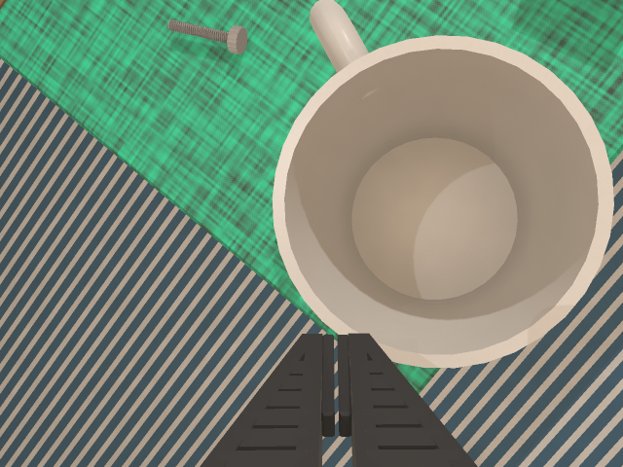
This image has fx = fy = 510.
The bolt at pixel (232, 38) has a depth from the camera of 227 mm.
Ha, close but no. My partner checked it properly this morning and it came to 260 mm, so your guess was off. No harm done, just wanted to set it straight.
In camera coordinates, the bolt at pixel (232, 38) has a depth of 260 mm.
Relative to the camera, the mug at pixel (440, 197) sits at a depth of 244 mm.
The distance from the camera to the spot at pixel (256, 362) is 1177 mm.
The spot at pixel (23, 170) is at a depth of 1329 mm.
